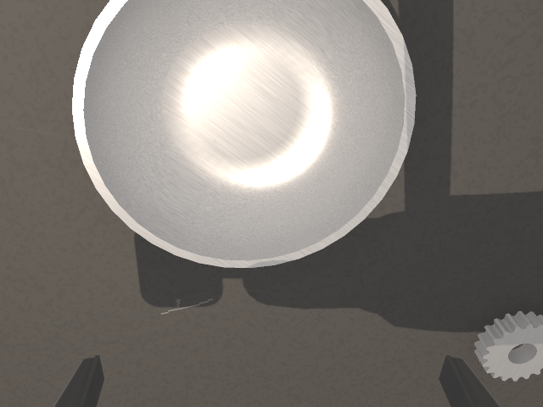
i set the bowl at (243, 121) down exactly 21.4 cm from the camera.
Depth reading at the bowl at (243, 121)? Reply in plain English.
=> That's 21.4 cm.
